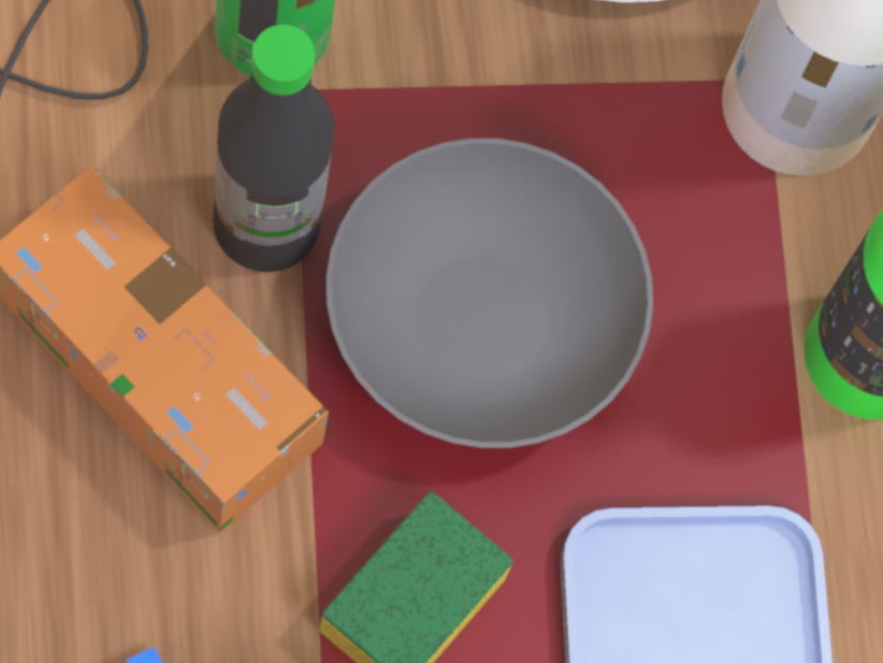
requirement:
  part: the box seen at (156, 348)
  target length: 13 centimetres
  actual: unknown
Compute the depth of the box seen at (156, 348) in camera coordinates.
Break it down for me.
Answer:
Actual span ≈ 19.4 cm
Edge pixels: (32, 214), (280, 479)
Apparent span = √((280 − 32)² + (479 − 214)²) = 363 px
Focal length ≈ 3060 px
Depth = focal length × actual span ÷ apparent span = 3060 × 19.4 ÷ 363 = 163.5 cm
